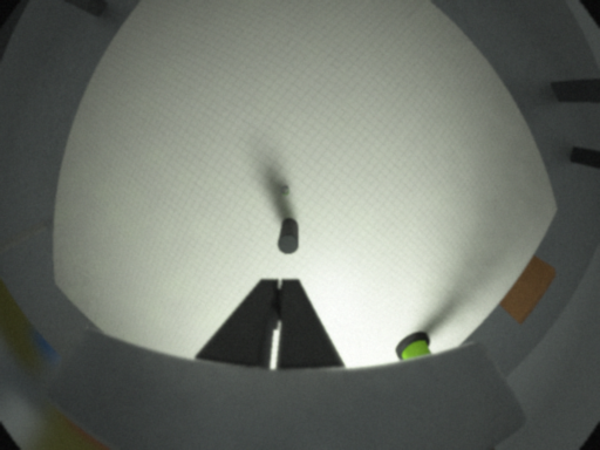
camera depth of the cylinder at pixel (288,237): 27 cm
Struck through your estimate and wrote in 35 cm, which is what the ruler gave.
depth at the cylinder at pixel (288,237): 35 cm
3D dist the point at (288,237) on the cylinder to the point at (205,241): 21 cm
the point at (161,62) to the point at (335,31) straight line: 37 cm
